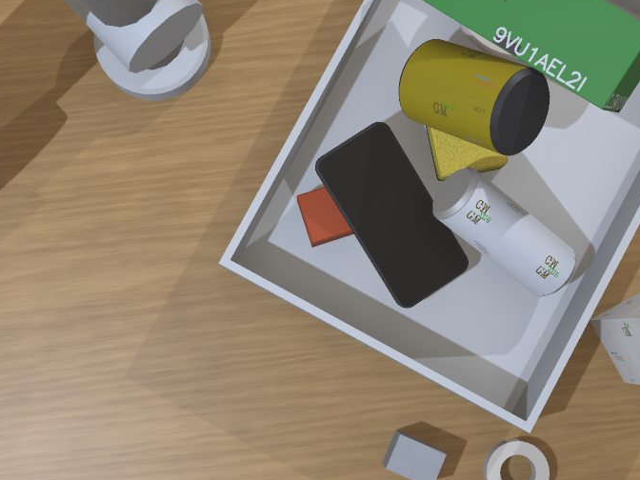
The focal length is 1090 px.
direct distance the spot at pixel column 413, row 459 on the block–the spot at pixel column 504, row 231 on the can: 0.212m
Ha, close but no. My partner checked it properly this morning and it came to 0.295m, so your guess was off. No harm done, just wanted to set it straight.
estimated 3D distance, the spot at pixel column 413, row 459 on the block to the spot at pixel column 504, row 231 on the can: 0.295m
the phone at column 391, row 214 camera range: 1.329m
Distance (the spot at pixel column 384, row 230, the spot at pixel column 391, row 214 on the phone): 0.022m
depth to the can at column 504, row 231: 1.284m
